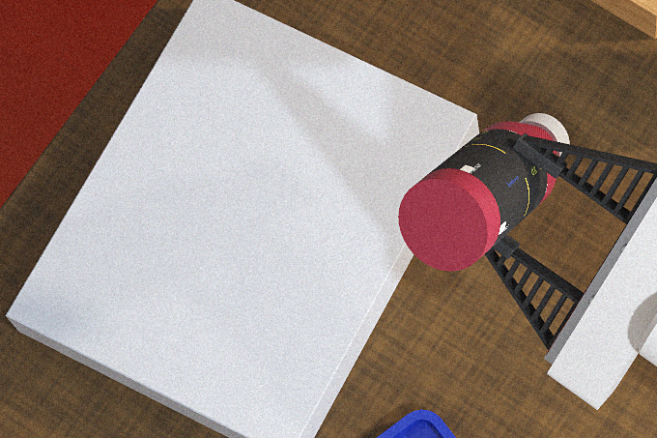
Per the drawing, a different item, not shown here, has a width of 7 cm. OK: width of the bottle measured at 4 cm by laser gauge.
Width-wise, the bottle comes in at 4 cm.
